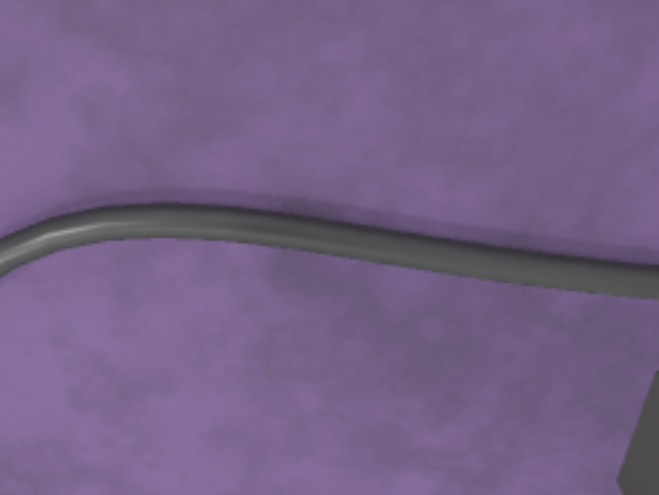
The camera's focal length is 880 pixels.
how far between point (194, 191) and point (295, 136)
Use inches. 0.8 in
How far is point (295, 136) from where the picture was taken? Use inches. 6.1 in
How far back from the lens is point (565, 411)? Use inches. 7.7 in
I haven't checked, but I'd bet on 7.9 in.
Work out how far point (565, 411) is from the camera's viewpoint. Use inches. 7.7 in
